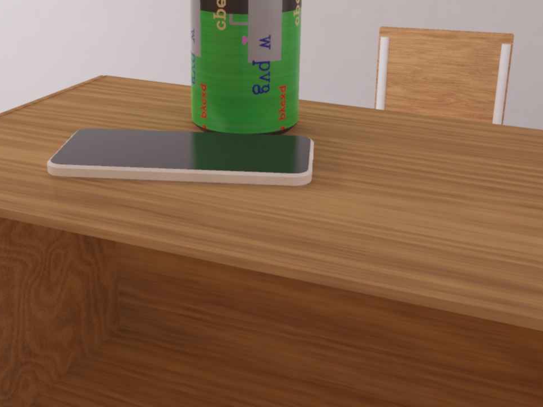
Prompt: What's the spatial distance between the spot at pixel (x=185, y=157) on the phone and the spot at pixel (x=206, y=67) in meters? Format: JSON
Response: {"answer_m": 0.079}

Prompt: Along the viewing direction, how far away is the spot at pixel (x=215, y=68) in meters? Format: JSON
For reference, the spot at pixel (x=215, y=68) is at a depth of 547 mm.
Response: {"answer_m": 0.547}

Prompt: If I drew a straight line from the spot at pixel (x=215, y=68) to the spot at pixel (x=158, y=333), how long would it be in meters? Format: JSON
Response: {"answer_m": 0.331}

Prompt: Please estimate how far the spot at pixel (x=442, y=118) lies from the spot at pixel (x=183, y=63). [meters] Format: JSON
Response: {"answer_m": 2.624}

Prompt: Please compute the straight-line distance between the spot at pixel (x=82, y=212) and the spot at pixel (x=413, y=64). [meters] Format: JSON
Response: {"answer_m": 2.44}

